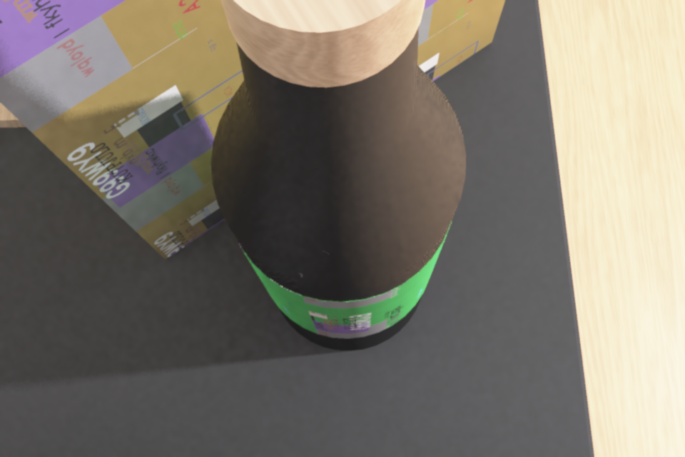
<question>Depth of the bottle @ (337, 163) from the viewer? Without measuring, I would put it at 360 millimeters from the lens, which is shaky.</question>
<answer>approx. 156 millimeters</answer>
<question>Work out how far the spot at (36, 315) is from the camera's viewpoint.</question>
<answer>approx. 334 millimeters</answer>
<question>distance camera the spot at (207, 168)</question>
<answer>approx. 285 millimeters</answer>
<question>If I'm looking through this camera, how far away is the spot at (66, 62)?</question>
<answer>approx. 186 millimeters</answer>
